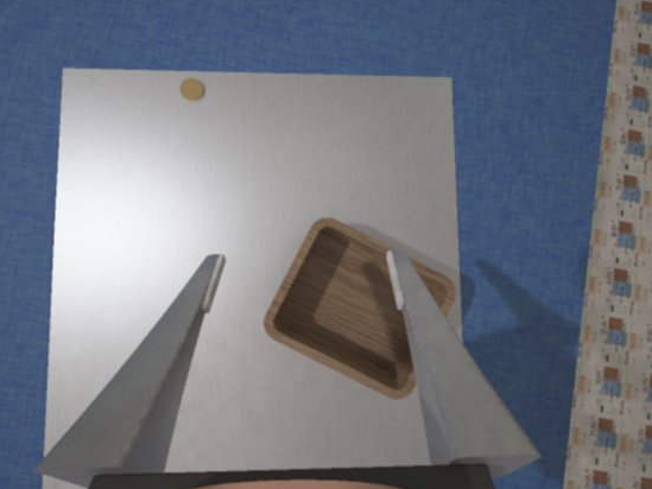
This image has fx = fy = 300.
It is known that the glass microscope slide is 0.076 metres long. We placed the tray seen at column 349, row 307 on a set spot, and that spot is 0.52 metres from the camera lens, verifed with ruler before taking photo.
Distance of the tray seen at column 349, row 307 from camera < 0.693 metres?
Yes
